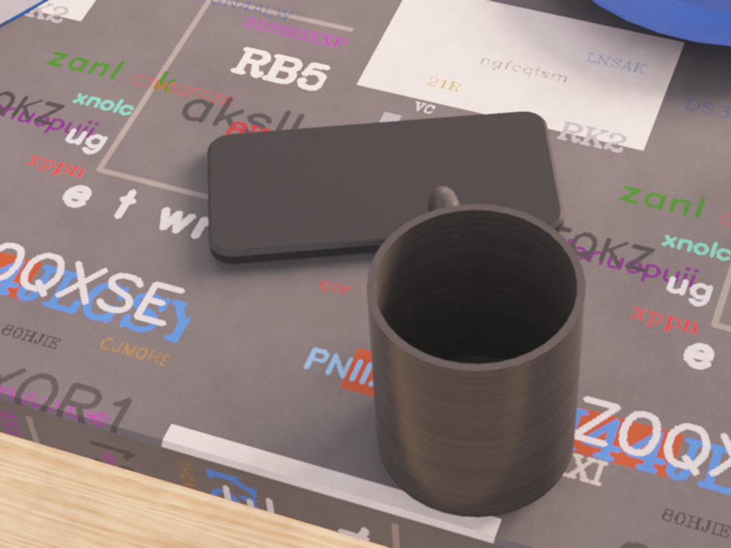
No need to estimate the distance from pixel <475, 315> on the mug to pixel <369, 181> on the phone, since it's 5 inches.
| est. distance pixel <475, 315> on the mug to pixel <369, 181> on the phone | 5 inches |
